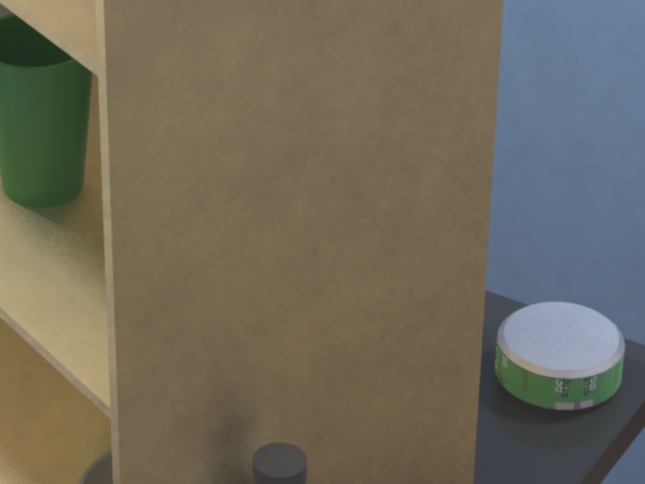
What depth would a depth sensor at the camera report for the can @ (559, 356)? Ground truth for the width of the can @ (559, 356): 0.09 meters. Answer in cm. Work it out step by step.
Real size ≈ 9.0 cm (from the question)
Endpoints: (496, 352), (623, 360)
Apparent size = sqrt((623 - 496)^2 + (360 - 352)^2) = 127 px
Focal length ≈ 2460 px
Depth = focal length * real size / apparent size = 2460 * 9.0 / 127 = 174.3 cm
